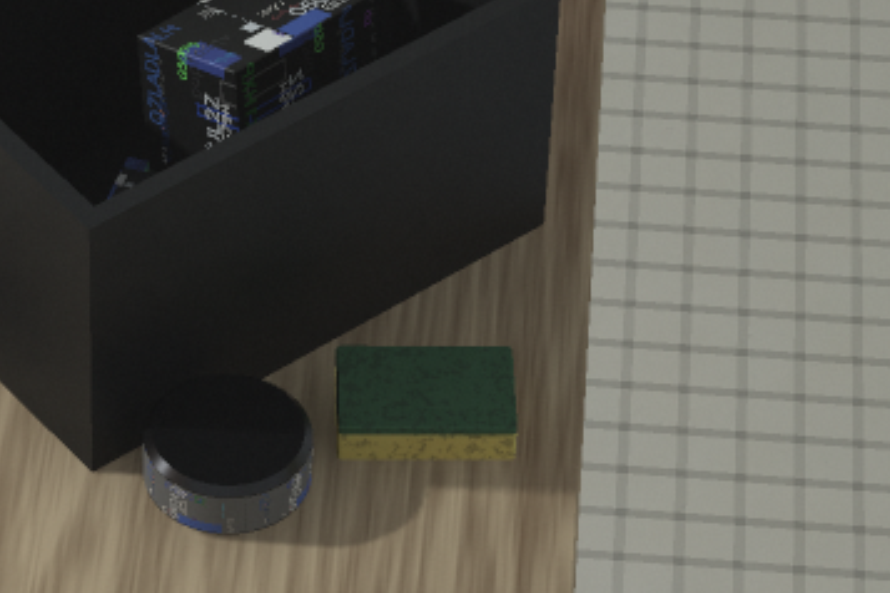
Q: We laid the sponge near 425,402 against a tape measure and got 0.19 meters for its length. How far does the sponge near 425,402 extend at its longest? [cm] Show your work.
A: Physical size = 19.0 cm (your figure)
There's nothing to calculate: the length is 19.0 cm.
